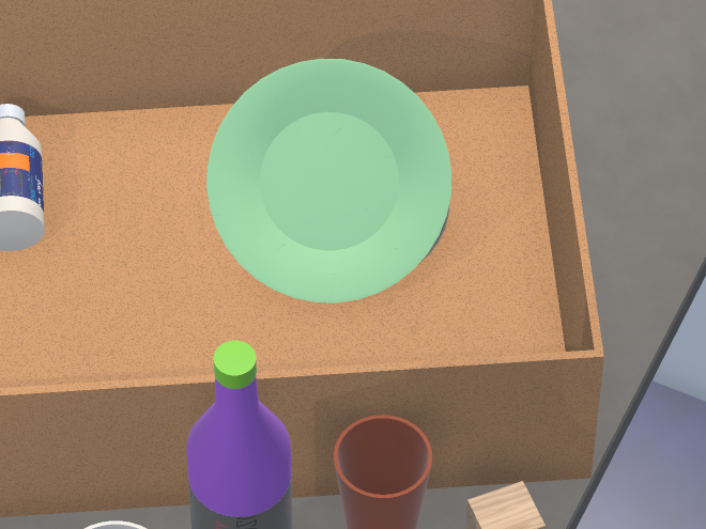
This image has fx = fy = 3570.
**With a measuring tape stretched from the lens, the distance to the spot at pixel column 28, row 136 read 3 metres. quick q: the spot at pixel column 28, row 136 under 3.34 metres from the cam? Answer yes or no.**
Yes.

